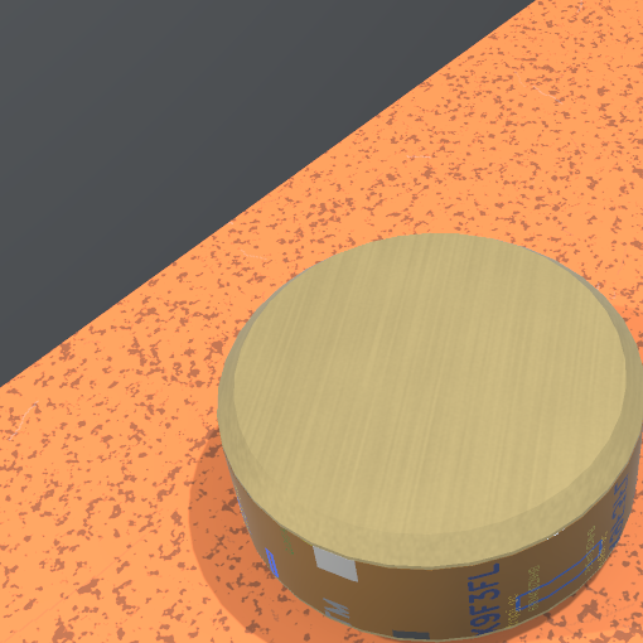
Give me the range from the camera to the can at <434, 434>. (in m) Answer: 0.228 m
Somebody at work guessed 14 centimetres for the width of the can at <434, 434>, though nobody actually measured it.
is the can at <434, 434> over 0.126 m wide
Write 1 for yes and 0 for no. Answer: 0
